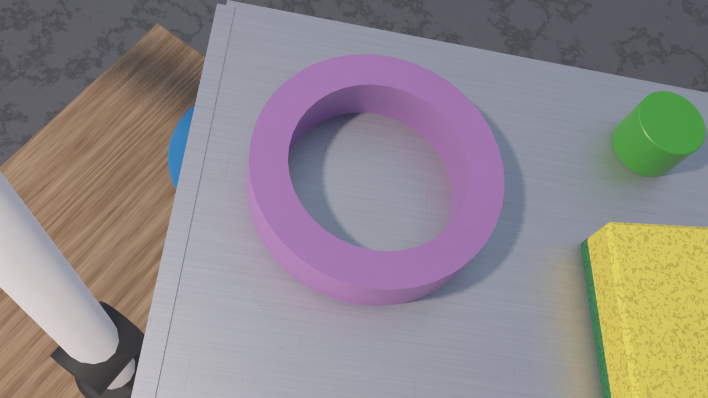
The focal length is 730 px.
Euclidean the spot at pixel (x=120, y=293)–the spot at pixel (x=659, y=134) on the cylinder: 58 centimeters
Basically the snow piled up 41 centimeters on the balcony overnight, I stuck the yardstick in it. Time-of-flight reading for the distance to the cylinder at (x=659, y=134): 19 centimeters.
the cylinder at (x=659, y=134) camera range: 19 centimeters
